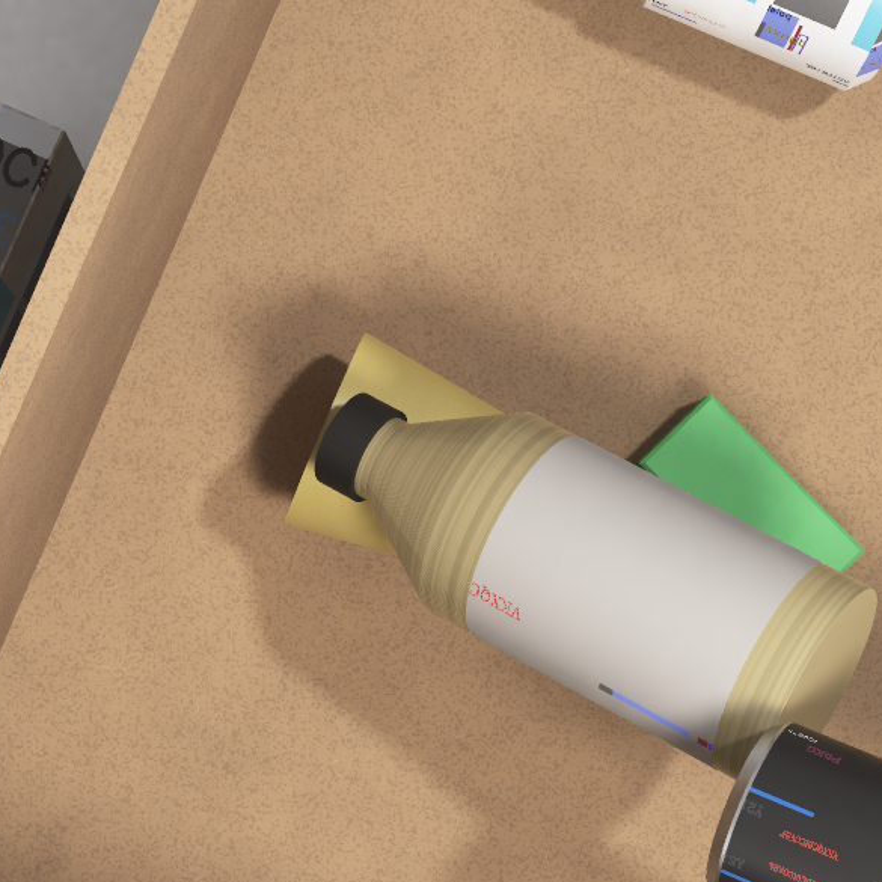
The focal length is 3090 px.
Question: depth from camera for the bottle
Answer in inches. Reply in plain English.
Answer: It's roughly 33.6 inches from the lens.

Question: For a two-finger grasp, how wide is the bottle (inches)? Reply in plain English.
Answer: 2.5 inches, roughly.

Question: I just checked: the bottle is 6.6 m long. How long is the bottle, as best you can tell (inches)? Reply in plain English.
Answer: I think there's been a mix-up: it looks like 6.6 inches, not 6.6 m.

